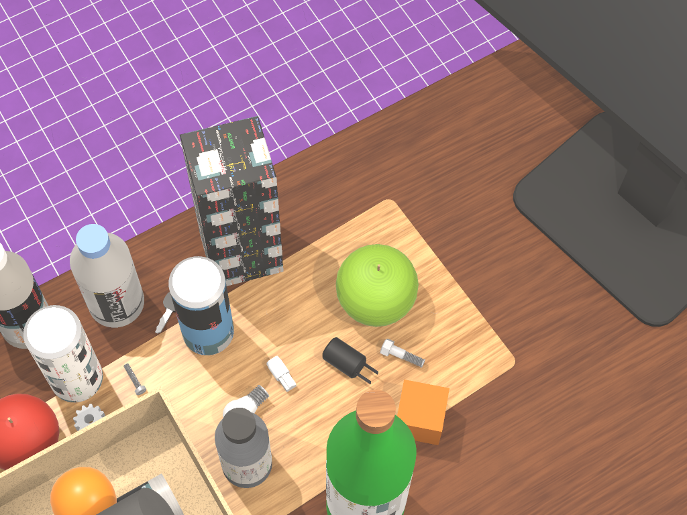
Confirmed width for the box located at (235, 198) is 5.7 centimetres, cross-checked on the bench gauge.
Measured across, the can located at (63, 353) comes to 3.8 centimetres.
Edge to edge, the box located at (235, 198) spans 5.7 centimetres.
